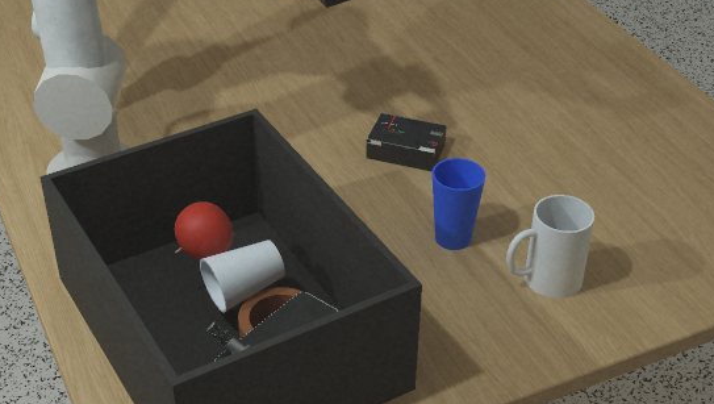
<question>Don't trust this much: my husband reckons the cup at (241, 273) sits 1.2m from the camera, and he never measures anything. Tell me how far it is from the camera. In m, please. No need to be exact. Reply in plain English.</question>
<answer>About 1.4m.</answer>
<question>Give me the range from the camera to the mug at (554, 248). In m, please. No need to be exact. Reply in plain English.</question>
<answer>That's 1.5m.</answer>
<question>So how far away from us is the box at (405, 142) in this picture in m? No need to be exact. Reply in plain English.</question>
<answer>About 1.7m.</answer>
